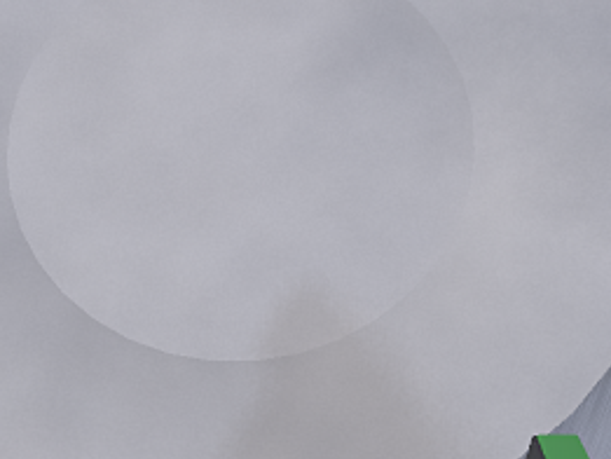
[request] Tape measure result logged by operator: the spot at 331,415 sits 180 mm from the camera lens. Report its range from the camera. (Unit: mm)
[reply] It's 180 mm.
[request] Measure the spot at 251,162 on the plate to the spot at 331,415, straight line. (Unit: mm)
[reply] It comes to 55 mm.
